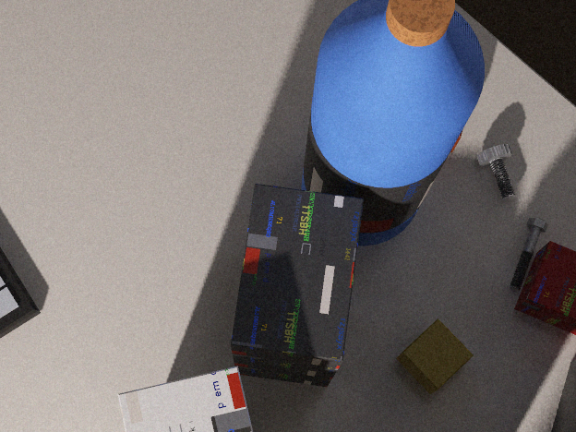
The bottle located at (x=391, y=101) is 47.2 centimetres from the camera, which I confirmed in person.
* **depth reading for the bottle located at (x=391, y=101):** 47.2 centimetres.
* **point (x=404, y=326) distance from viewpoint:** 67.2 centimetres.
